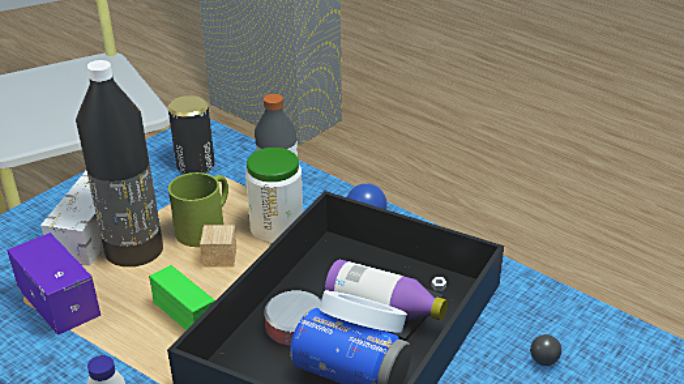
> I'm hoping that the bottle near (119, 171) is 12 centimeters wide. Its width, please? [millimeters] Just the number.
85
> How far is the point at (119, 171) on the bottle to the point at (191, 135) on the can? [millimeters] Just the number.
267
